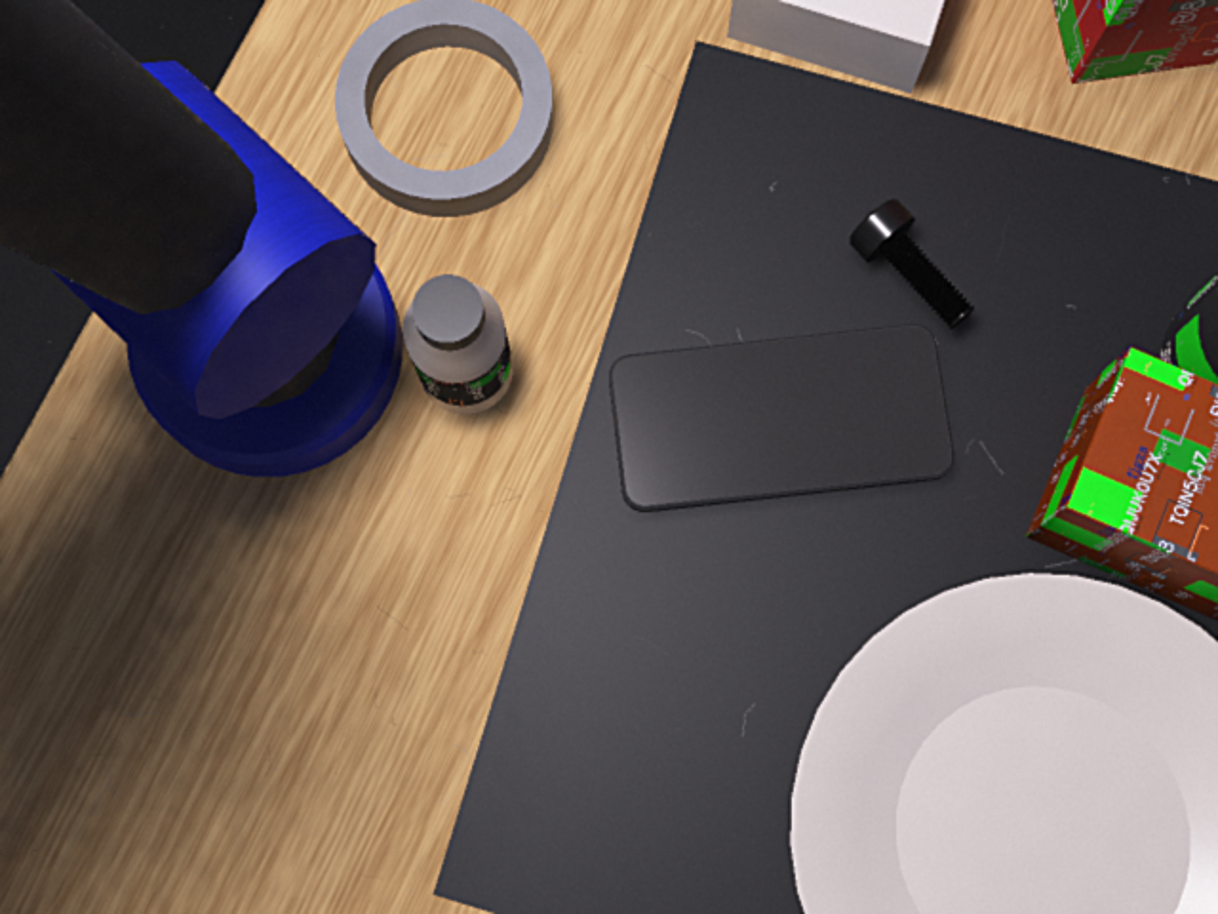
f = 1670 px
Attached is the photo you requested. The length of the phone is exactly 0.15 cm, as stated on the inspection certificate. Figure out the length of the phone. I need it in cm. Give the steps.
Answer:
0.15 cm can't be right, so I'll go by the picture.
Depth ≈ 78.1 cm
Opposite edges: (614, 436), (944, 399)
Apparent size = √((944 − 614)² + (436 − 399)²) = 332 px
Physical size = depth × apparent size ÷ focal length = 78.1 × 332 ÷ 1670 = 15.5 cm
